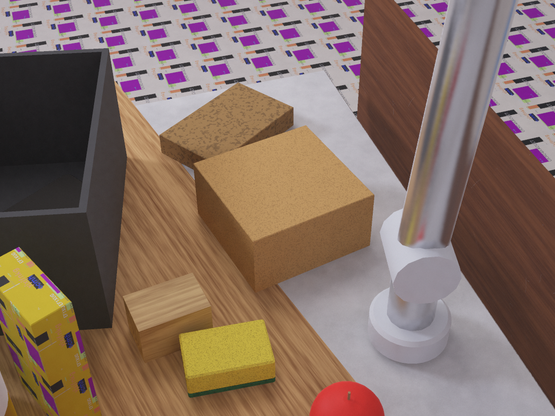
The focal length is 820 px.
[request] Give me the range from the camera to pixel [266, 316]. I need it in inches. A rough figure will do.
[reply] 36 inches
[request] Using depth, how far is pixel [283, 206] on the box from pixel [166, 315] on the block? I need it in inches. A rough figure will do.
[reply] 7 inches
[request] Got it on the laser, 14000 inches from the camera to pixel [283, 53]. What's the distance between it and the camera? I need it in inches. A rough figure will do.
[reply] 14000 inches can't be right. It looks like about 114 inches.
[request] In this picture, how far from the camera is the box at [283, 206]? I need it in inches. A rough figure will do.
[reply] 36 inches
